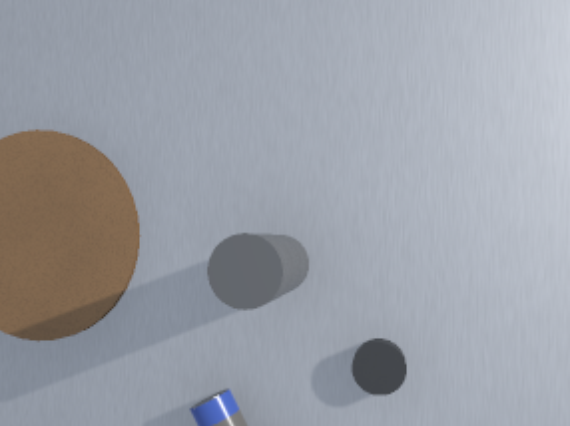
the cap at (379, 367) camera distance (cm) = 26.7
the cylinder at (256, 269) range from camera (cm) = 21.5
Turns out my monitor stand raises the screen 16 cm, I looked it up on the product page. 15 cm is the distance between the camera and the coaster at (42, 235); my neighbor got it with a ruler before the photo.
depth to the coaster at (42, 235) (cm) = 15
